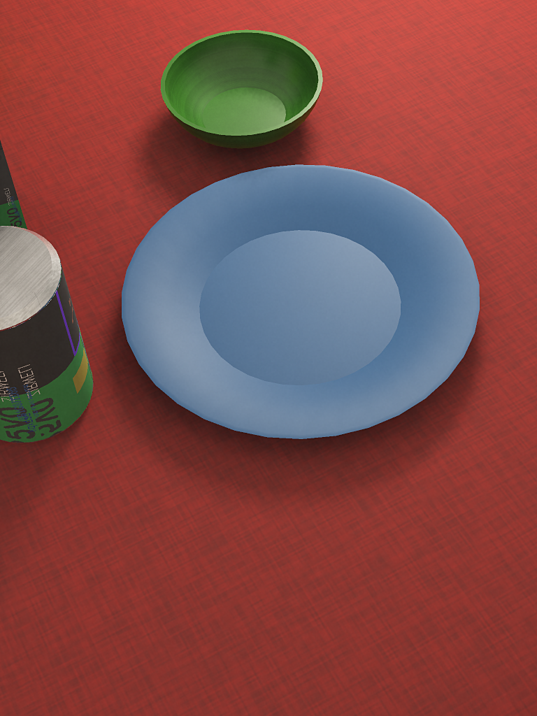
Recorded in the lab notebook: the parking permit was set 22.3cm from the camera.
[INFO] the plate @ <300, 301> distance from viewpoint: 70.8cm
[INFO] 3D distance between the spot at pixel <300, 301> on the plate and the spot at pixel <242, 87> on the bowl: 20.9cm
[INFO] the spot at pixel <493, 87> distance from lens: 82.8cm
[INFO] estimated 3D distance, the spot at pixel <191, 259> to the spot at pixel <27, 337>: 16.8cm
